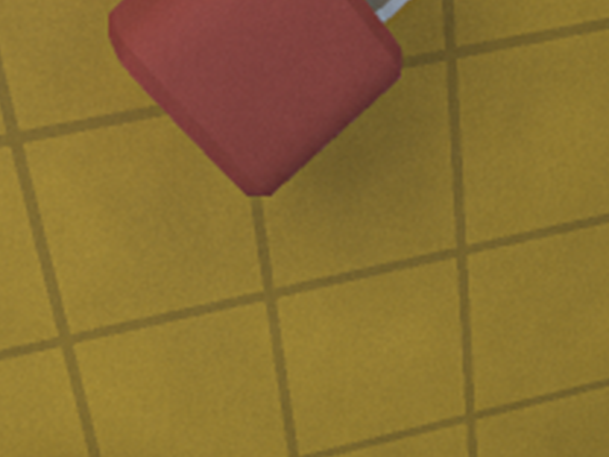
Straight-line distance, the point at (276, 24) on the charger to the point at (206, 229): 4.6 cm.
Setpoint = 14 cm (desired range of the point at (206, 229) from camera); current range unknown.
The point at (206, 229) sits 12.9 cm from the camera.
